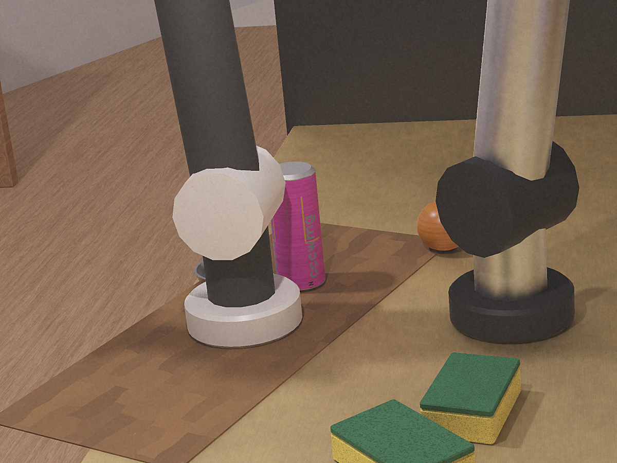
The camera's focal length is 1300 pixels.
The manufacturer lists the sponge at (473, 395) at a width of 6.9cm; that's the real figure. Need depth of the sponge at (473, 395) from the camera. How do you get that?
True span = 6.9 cm (as stated)
Opposite edges: (439, 372), (510, 409)
Span in the image = √((510 - 439)² + (409 - 372)²) = 80 px
Depth = focal length · true span / span in the image = 1300 · 6.9 / 80 = 112.1 cm
